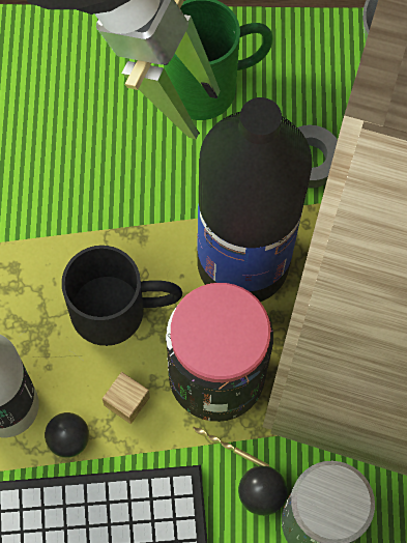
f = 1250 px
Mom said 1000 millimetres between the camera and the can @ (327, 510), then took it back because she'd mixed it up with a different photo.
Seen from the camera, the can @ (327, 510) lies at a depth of 995 millimetres.
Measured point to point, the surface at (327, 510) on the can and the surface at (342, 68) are 474 millimetres apart.
